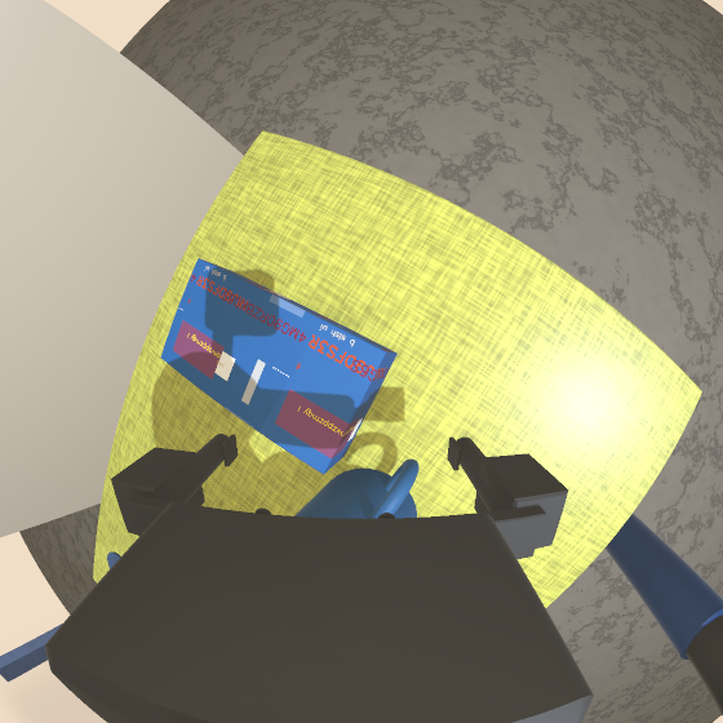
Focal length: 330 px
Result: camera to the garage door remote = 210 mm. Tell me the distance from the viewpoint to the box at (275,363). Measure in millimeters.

The depth at the box at (275,363) is 223 mm.

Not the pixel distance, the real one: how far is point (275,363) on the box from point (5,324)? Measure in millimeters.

As the crow flies, point (275,363) on the box to point (5,324) is 410 mm.

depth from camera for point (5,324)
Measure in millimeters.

The depth of point (5,324) is 247 mm.

